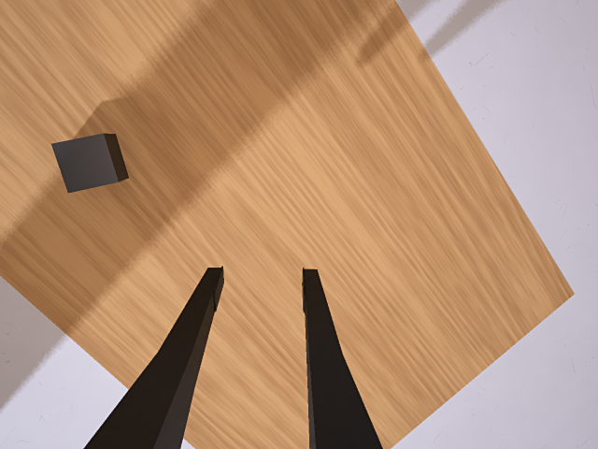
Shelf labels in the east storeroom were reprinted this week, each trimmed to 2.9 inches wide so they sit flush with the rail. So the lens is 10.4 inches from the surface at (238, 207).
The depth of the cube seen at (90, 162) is 8.6 inches.
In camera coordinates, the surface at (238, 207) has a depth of 10.4 inches.
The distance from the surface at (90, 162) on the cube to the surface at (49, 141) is 1.6 inches.
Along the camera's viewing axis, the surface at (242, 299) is 10.9 inches out.
